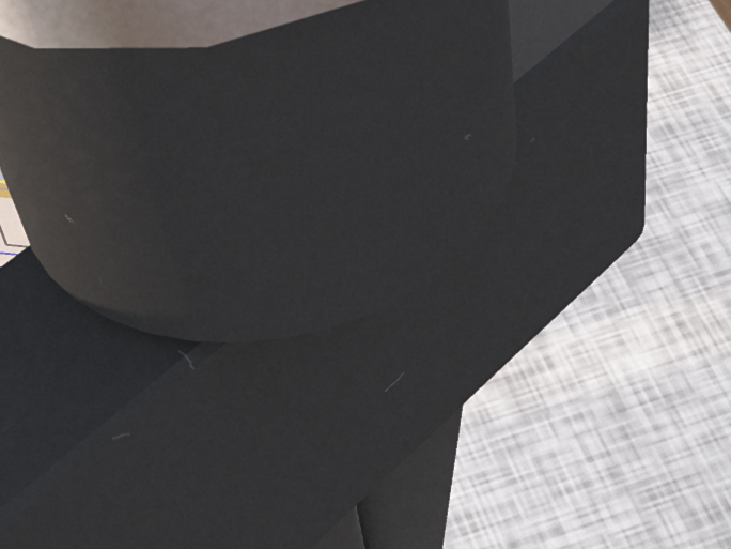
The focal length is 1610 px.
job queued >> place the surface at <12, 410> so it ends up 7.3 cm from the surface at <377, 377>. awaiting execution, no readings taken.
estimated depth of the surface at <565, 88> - 23.5 cm
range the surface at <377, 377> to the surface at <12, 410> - 5.8 cm
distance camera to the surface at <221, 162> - 17.4 cm
